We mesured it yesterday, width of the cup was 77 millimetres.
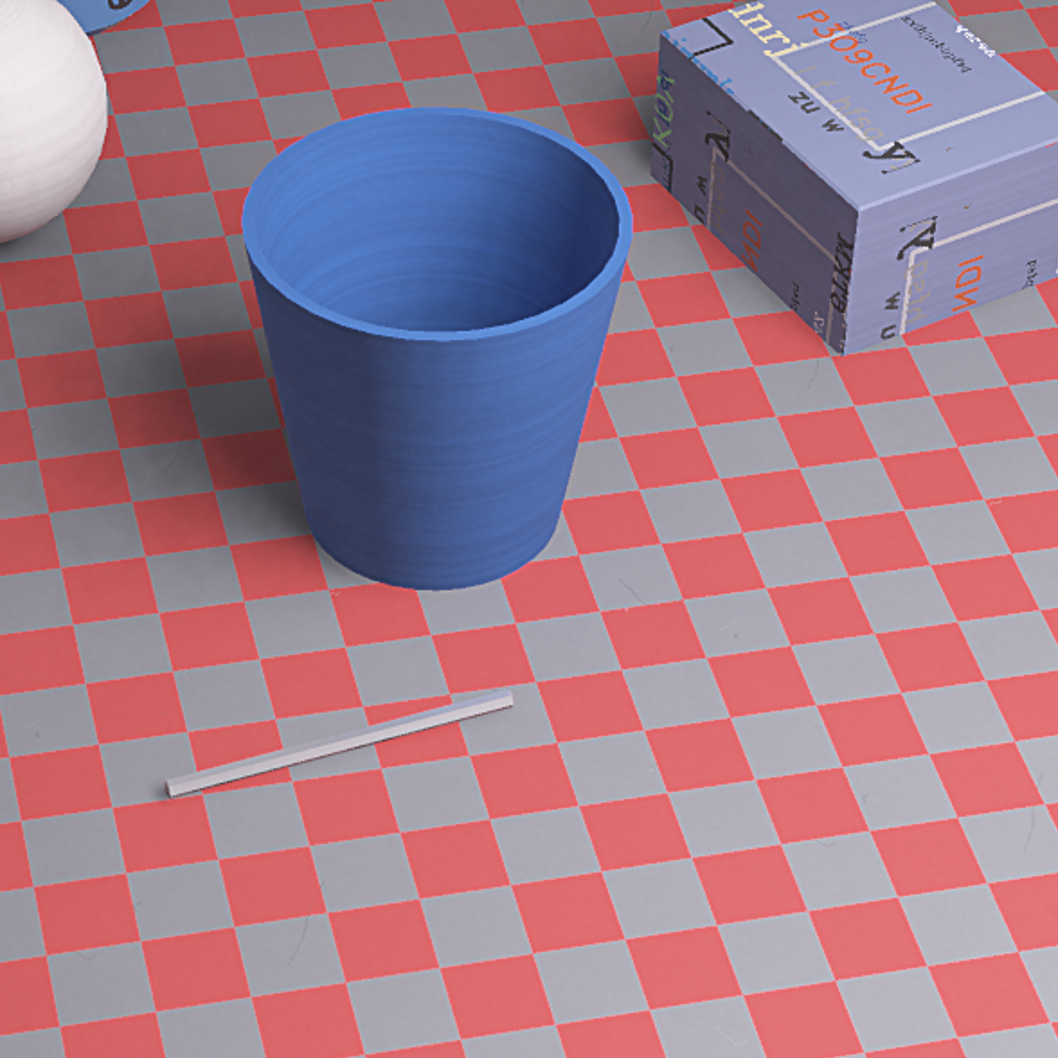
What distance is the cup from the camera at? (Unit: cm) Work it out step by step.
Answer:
Physical span = 7.7 cm, as given
Edges: (258, 301), (592, 388)
Span in pixels = sqrt((592 - 258)^2 + (388 - 301)^2) = 345 px
Focal length: about 3540 px
Depth = focal length * physical span / span in pixels = 3540 * 7.7 / 345 = 79.0 cm
